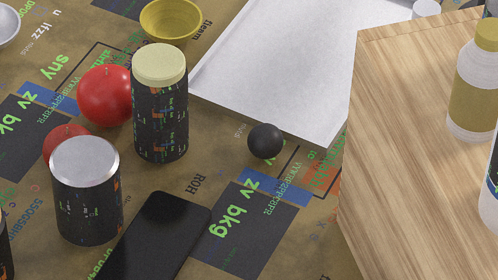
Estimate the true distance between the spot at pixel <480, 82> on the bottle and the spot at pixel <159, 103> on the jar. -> around 43.8 centimetres
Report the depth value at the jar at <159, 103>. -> around 143.3 centimetres
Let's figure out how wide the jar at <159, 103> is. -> around 6.3 centimetres
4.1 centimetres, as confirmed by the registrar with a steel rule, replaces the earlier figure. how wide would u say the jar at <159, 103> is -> 4.1 centimetres
